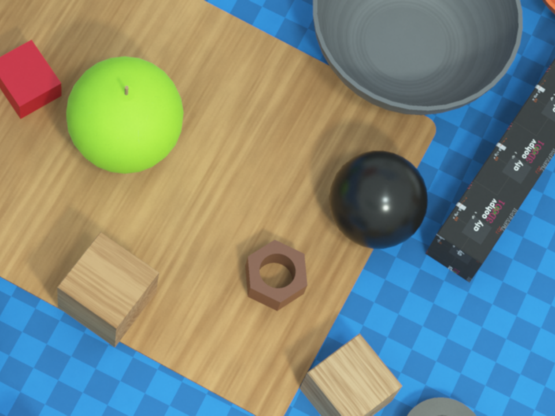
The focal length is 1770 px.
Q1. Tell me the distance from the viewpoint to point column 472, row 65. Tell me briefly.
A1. Roughly 126.1 cm.

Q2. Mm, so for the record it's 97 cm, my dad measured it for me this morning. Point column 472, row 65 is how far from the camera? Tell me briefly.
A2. 97 cm.

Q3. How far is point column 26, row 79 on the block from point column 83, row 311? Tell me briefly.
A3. I get 13.4 cm.

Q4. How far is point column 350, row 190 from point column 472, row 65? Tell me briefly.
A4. Straight line: 12 cm.

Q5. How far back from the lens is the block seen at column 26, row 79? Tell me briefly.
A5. 93.2 cm from the camera.

